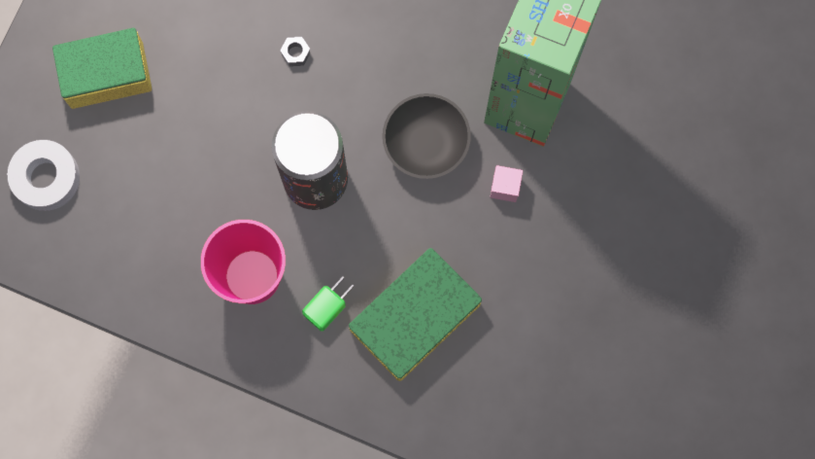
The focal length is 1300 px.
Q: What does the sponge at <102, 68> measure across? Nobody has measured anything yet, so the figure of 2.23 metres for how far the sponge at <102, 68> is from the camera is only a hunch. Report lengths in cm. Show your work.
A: Depth ~ 131.0 cm
Edges: (58, 78), (146, 58)
Size in the image = sqrt((146 - 58)**2 + (78 - 58)**2) = 90 px
Real size = depth * size in the image / focal length = 131.0 * 90 / 1300 = 9.1 cm
